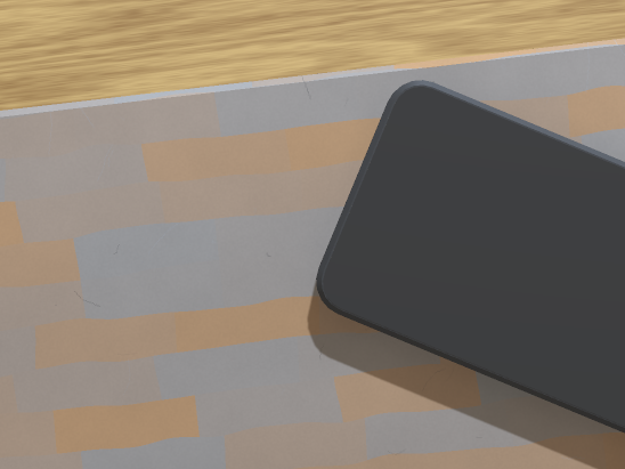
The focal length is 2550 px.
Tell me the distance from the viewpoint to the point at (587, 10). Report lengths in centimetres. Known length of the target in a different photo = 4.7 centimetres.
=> approx. 157.4 centimetres
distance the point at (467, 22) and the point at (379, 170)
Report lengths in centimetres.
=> approx. 83.1 centimetres
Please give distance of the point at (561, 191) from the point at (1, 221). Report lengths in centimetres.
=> approx. 16.7 centimetres
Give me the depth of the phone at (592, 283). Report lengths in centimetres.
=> approx. 75.5 centimetres
